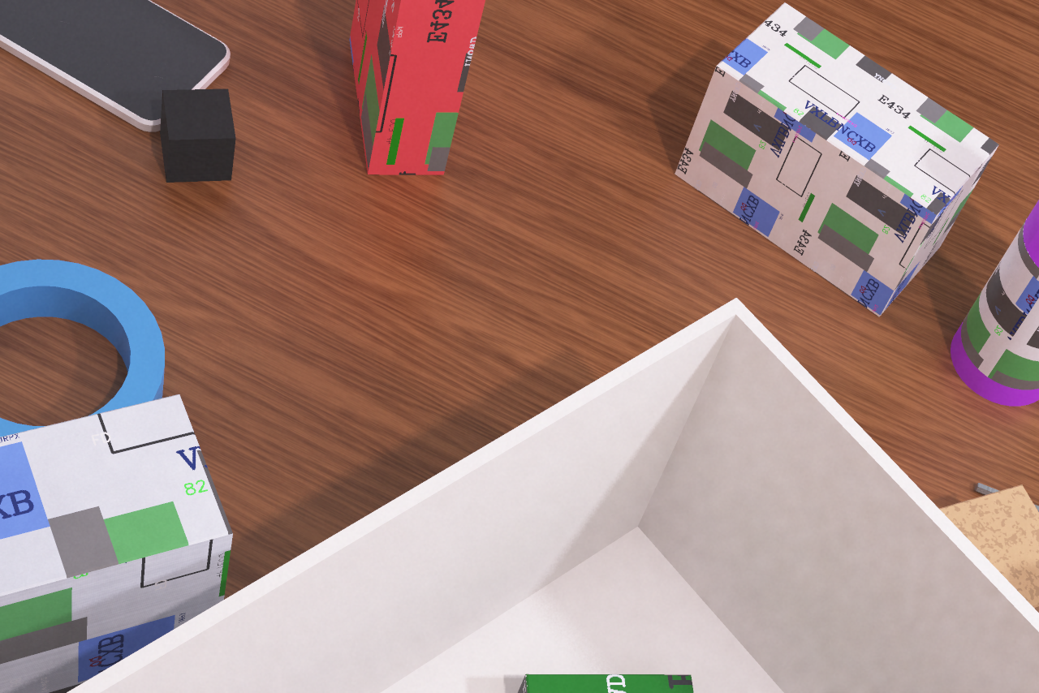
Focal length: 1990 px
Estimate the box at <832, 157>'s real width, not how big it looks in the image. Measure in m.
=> 0.145 metres
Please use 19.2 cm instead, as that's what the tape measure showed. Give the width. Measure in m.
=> 0.192 metres
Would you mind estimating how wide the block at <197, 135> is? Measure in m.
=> 0.047 metres
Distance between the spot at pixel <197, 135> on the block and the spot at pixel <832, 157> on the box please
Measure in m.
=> 0.41 metres
